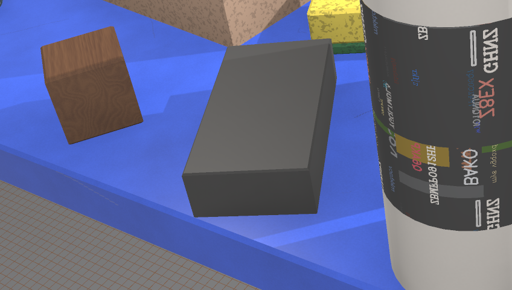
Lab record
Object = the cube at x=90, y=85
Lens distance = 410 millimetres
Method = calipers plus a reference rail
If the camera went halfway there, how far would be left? 205 millimetres
